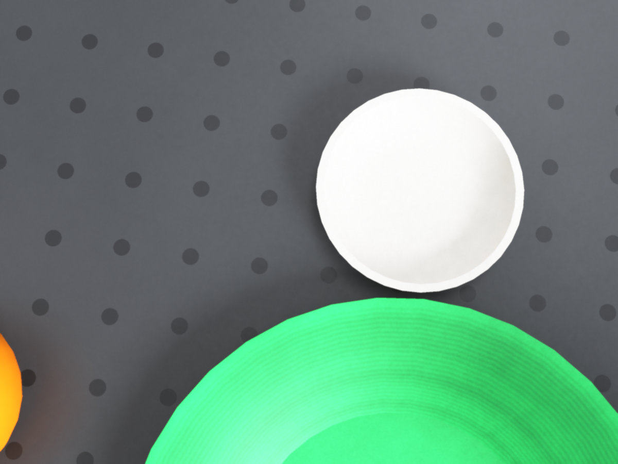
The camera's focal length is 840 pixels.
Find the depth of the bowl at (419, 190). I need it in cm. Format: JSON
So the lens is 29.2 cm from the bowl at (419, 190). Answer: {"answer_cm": 29.2}
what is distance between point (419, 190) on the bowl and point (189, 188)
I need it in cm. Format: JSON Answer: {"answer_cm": 8.1}
